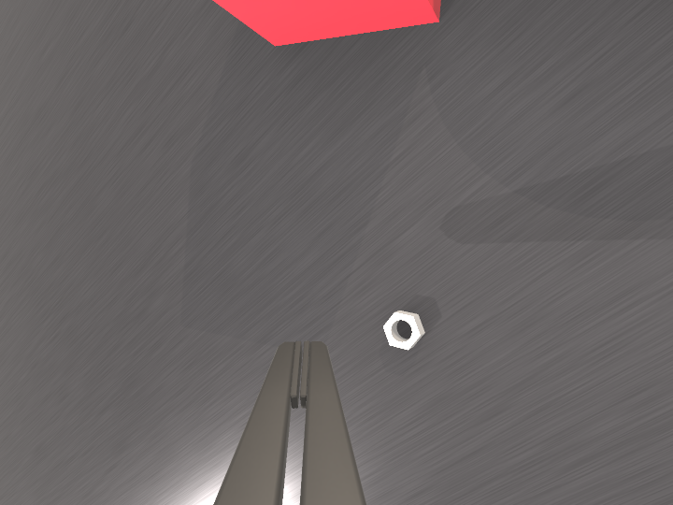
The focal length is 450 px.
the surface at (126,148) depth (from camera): 18 cm
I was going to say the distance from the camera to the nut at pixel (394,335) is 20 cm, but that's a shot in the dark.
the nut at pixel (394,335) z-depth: 13 cm
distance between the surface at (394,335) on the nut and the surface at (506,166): 6 cm
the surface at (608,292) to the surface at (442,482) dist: 7 cm
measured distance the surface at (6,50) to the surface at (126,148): 11 cm
